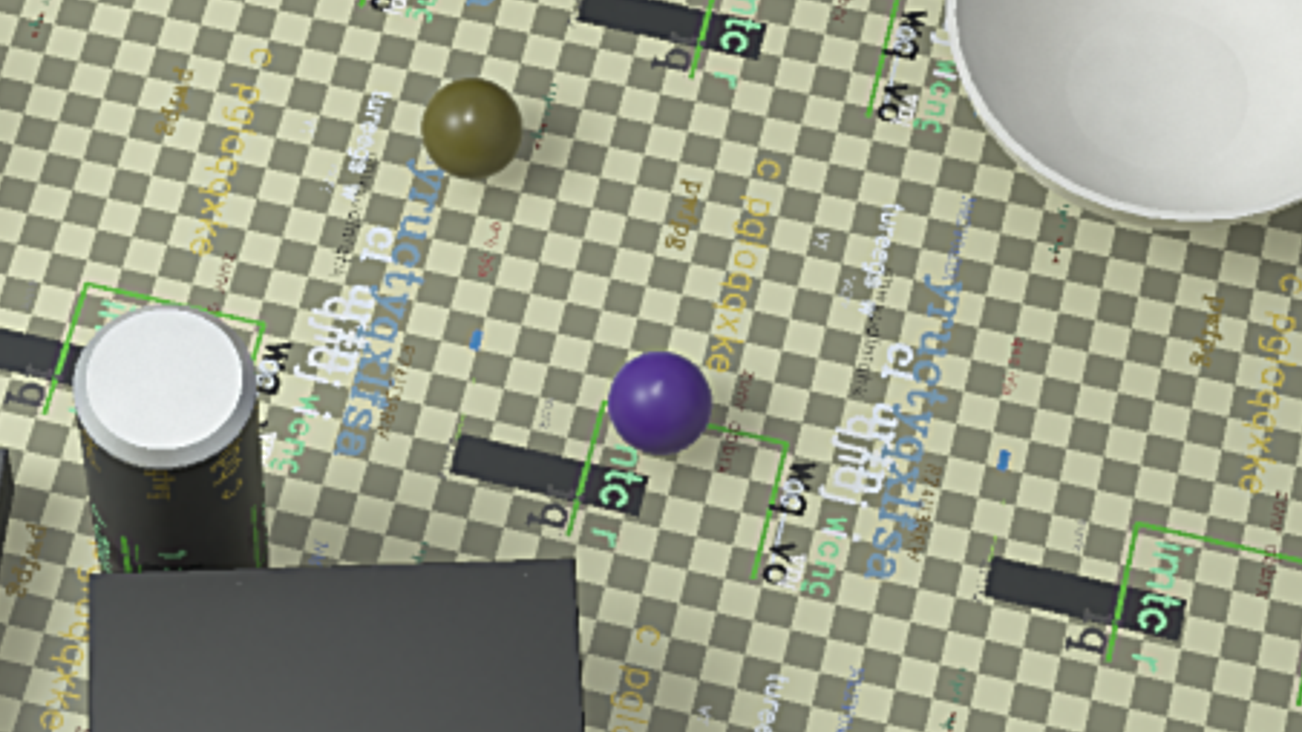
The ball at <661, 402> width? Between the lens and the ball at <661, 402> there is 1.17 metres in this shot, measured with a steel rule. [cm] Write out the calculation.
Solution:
Distance from the camera = 117.0 cm (your figure)
Opposite edges: (609, 403), (710, 403)
Size in the image = 710 - 609 = 101 px
Focal length ≈ 4490 px
True size = distance from the camera * size in the image / focal length = 117.0 * 101 / 4490 = 2.6 cm
